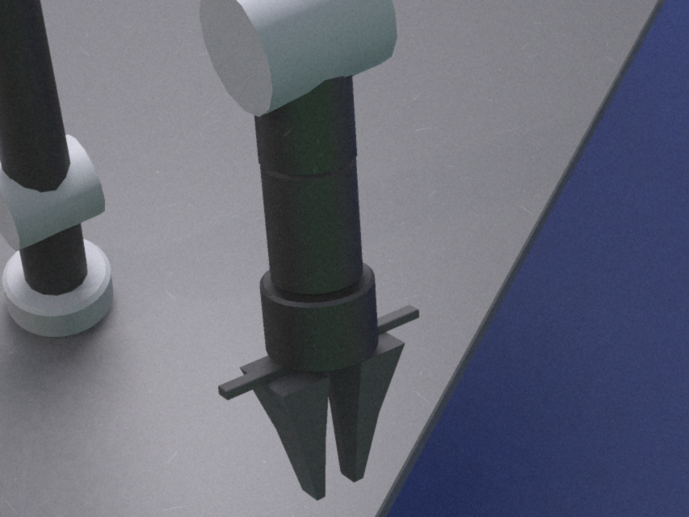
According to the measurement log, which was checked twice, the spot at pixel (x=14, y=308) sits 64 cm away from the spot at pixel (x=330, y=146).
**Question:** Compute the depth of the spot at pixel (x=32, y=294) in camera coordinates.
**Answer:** The camera is 140.5 cm from the spot at pixel (x=32, y=294).

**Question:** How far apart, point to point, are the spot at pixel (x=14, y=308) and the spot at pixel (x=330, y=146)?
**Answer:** I get 64 cm.

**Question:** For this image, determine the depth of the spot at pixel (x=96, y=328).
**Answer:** That's 143.2 cm.

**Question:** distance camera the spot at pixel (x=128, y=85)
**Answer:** 167.1 cm from the camera.

